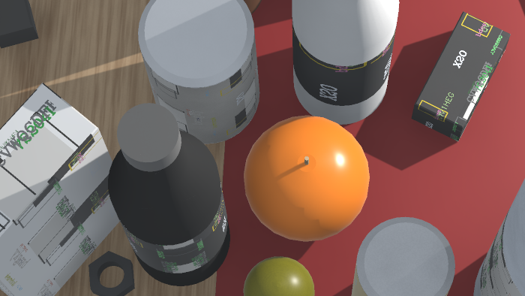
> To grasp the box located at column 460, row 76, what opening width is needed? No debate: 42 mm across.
42 mm
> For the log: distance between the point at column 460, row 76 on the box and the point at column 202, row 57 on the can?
224 mm
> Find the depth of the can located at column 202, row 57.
1145 mm
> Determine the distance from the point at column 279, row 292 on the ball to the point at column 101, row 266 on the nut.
143 mm
